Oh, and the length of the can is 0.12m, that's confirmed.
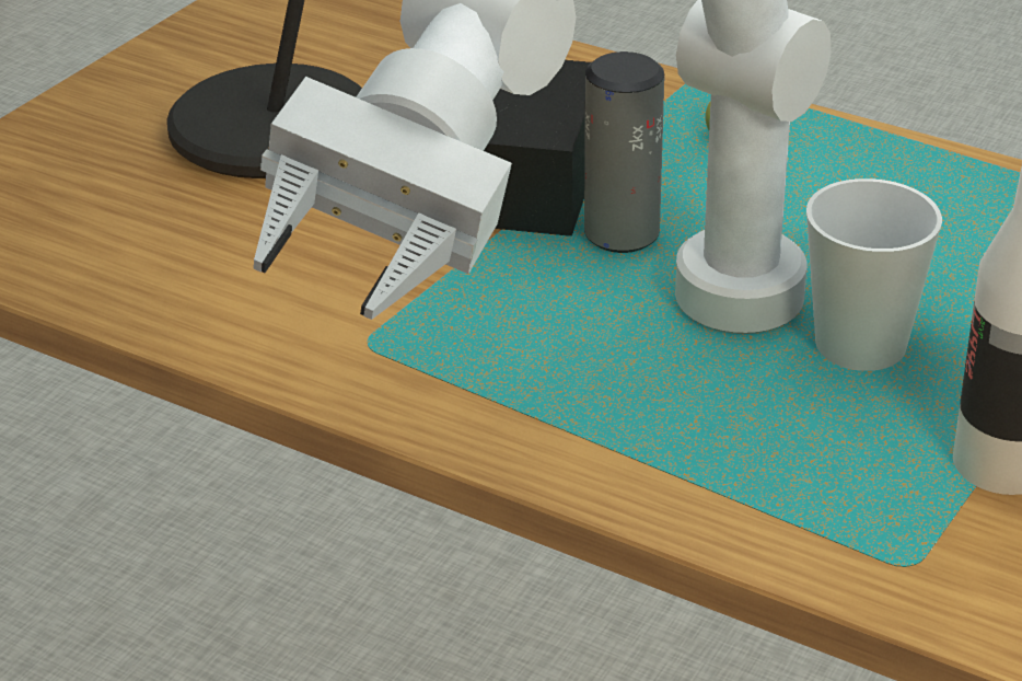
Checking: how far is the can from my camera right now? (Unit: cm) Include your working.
True size = 12.0 cm (as stated)
Endpoints: (622, 252), (625, 52)
Size in the image = √((625 - 622)² + (252 - 52)²) = 200 px
Focal length ≈ 1930 px
Distance = focal length · true size / size in the image = 1930 · 12.0 / 200 = 115.8 cm
